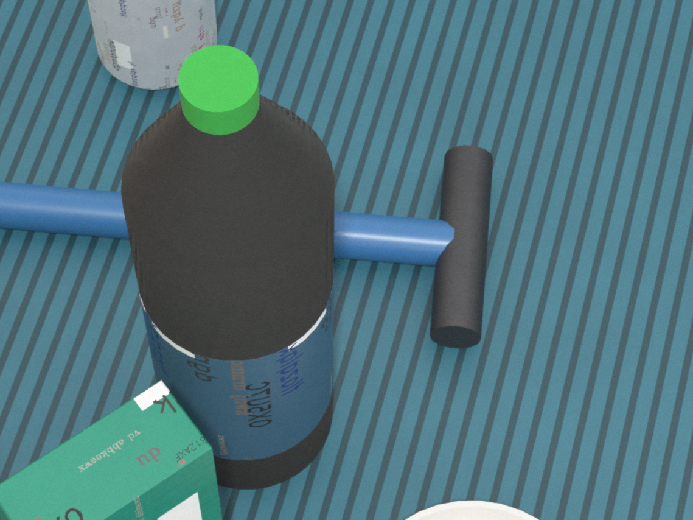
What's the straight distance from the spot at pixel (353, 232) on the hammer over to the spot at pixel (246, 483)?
147 mm.
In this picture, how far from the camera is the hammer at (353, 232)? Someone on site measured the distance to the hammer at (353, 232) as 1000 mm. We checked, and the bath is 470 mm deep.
1000 mm.
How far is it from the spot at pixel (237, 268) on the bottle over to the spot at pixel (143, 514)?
119 mm.
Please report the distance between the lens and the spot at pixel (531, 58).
1083 mm.
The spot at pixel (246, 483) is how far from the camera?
951 mm.
